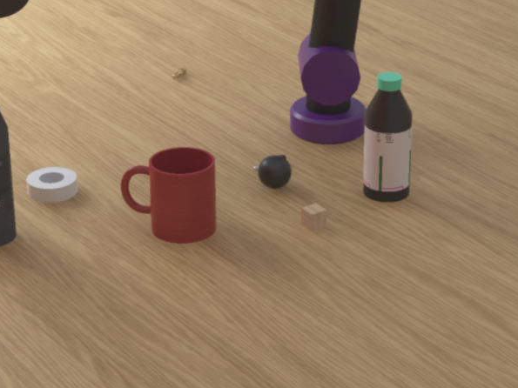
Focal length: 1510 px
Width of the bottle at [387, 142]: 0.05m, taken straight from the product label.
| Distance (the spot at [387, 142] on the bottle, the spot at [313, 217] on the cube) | 0.12m |
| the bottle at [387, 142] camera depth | 1.64m |
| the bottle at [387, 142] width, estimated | 0.05m |
